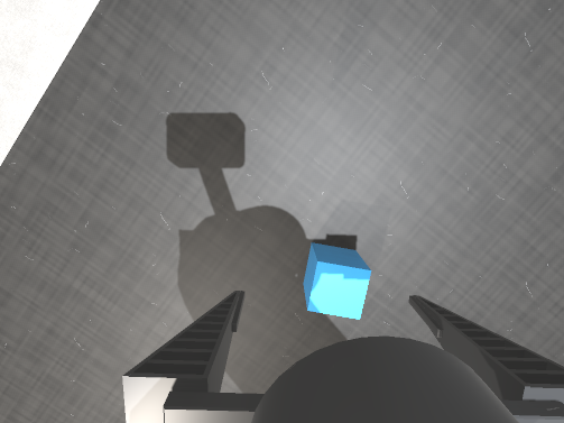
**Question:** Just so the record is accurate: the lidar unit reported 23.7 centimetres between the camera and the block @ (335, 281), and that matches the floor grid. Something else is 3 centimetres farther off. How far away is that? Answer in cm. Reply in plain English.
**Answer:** Going by the figure you gave, it's 26.7 centimetres.

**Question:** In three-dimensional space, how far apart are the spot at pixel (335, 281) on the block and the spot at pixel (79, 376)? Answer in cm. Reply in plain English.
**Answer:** It comes to 27.6 centimetres.

